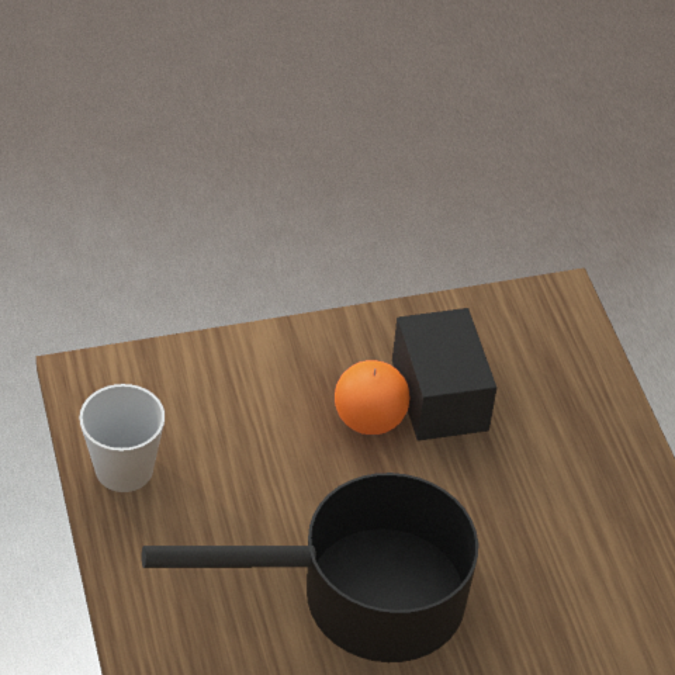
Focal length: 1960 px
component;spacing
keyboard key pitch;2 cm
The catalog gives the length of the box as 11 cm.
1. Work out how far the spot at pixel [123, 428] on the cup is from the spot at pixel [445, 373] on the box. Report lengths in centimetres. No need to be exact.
About 28 cm.
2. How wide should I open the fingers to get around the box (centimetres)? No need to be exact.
About 7 cm.
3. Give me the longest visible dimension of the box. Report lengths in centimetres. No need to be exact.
11 cm.
